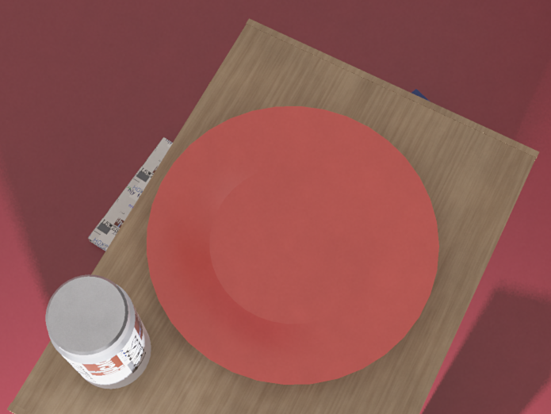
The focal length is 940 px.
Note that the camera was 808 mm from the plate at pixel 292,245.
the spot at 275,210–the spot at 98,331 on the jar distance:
221 mm
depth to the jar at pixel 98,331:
654 mm
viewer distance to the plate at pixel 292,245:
808 mm
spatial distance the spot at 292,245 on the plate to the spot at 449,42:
770 mm
